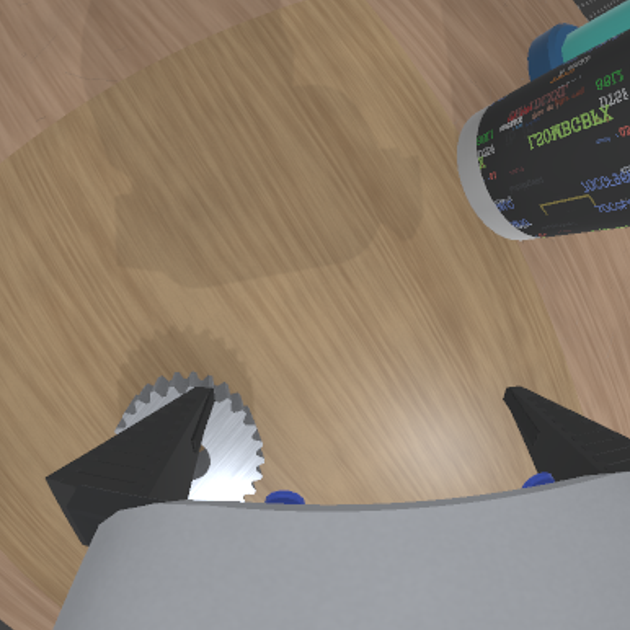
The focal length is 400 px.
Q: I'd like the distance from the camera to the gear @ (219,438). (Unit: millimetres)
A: About 119 mm
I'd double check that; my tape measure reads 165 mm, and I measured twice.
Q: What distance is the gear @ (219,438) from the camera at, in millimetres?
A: 165 mm
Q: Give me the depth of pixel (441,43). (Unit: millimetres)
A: About 215 mm
